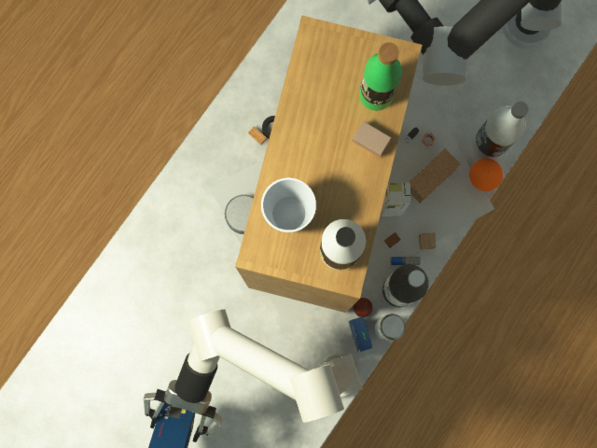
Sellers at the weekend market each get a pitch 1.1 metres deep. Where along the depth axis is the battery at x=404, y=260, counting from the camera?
Around 2.09 metres.
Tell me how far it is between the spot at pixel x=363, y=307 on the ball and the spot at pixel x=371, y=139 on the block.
Around 0.52 metres.
